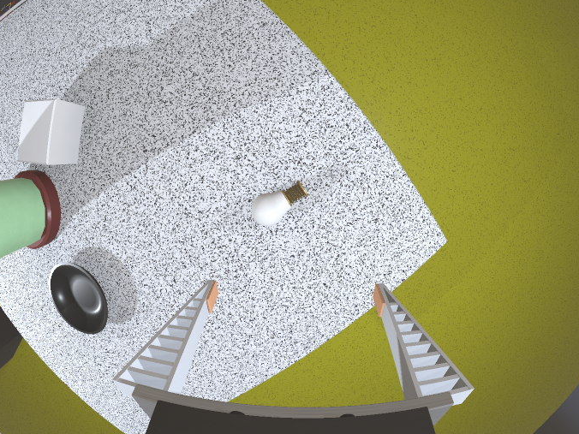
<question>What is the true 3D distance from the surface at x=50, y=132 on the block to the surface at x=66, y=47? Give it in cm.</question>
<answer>12.6cm</answer>
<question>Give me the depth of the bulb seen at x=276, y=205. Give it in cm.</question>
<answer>22cm</answer>
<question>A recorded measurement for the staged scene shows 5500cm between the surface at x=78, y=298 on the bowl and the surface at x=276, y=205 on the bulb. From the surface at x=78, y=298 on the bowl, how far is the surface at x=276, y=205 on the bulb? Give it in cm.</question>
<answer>Roughly 26cm. The 5500cm figure must have the wrong number or unit.</answer>
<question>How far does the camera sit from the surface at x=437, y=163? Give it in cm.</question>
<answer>94.1cm</answer>
